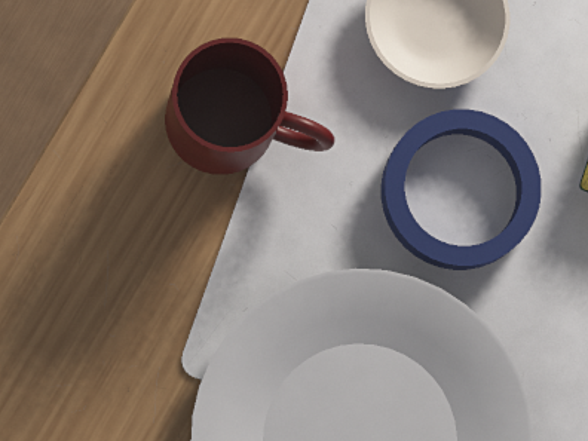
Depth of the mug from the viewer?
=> 2.11 m
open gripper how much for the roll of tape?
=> 0.1 m
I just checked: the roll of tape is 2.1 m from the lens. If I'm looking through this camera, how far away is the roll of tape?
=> 2.1 m
